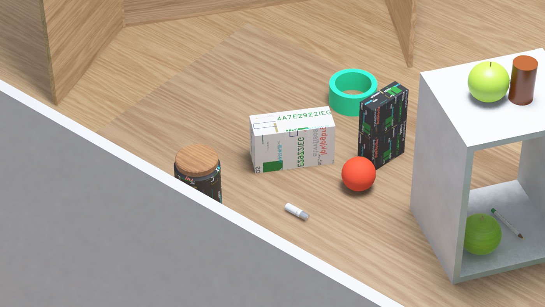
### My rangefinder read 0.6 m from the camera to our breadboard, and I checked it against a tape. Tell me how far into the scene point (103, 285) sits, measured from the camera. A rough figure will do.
The camera is 2.5 m from point (103, 285).

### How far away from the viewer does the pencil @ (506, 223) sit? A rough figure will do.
2.6 m or so.

